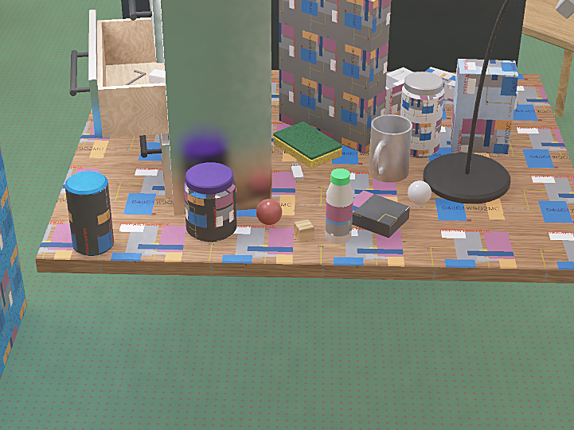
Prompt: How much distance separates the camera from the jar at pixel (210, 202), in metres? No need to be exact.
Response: Somewhere near 1.7 meters.

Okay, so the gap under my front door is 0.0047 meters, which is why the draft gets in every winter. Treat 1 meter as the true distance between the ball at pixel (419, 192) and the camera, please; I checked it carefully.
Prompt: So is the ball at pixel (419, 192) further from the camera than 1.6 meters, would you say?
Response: No.

